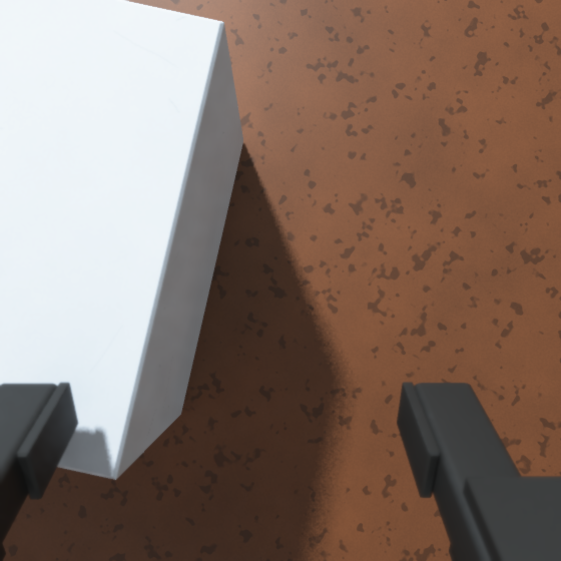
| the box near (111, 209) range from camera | 11.8 centimeters |
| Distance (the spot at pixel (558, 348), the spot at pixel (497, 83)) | 11 centimeters |
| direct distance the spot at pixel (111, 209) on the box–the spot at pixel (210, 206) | 4.7 centimeters |
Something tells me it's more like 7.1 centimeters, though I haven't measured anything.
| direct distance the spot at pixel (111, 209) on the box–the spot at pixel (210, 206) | 4.7 centimeters |
